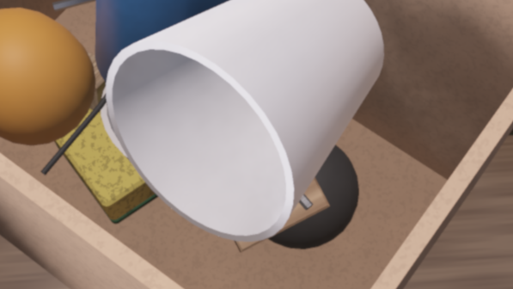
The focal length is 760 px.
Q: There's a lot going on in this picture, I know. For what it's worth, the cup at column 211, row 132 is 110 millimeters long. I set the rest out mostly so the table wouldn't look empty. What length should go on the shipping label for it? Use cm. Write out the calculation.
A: Physical span ≈ 11.0 cm, as given
No estimate is needed, so the answer is 11.0 cm.
